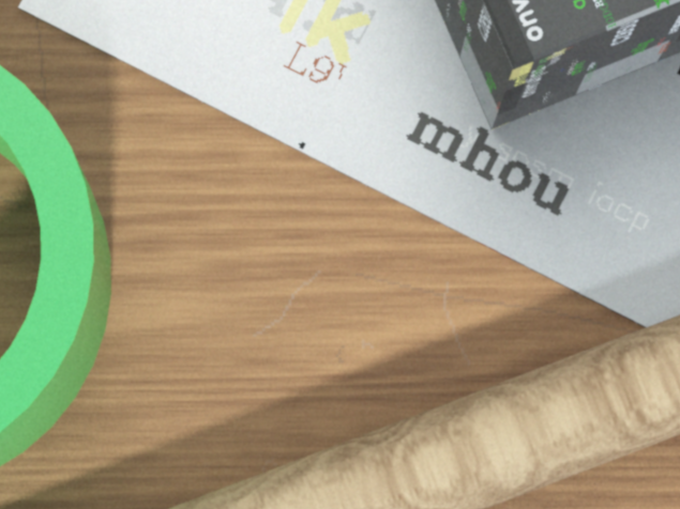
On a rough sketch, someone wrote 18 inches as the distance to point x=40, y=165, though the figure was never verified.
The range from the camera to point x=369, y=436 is 21 inches.
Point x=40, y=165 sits 21 inches from the camera.
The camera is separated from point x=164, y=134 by 23 inches.
